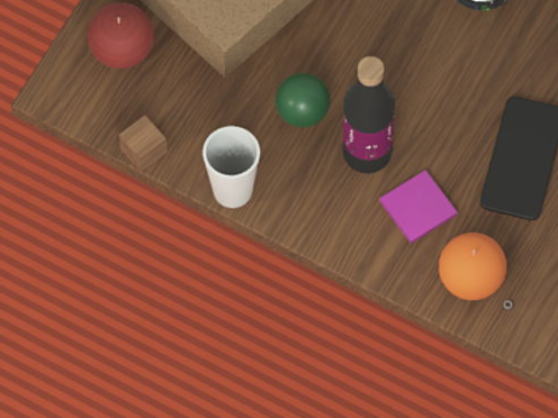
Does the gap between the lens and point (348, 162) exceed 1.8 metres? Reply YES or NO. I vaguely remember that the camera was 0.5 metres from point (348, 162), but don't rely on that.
YES.
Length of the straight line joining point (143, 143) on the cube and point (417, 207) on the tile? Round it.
0.3 metres.
